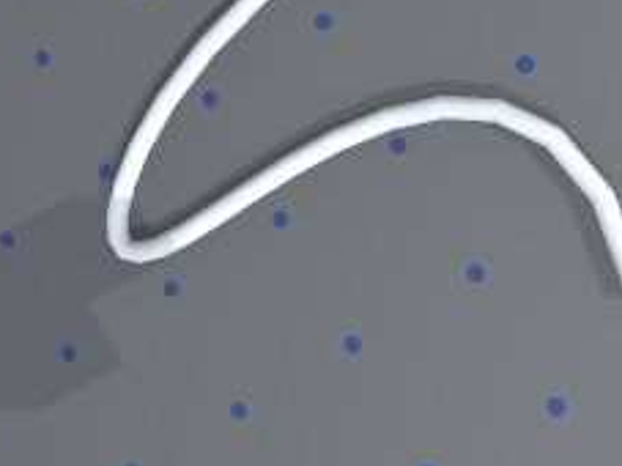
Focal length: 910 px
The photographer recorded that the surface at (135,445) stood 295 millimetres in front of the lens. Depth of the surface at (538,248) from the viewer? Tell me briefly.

In camera coordinates, the surface at (538,248) has a depth of 248 millimetres.

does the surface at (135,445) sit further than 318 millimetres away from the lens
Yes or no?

no

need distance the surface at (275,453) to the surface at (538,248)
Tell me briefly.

From the surface at (275,453) to the surface at (538,248) it is 100 millimetres.

